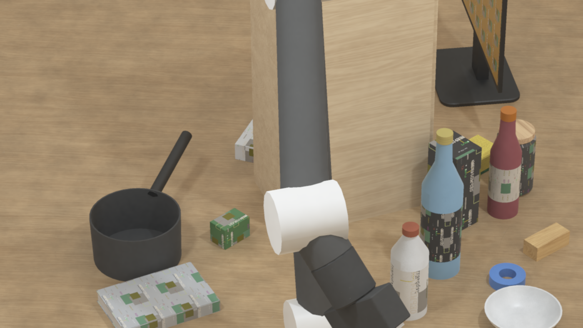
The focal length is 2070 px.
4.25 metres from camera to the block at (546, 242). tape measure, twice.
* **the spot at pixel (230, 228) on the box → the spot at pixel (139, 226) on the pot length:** 0.21 metres
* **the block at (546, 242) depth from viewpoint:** 4.25 metres
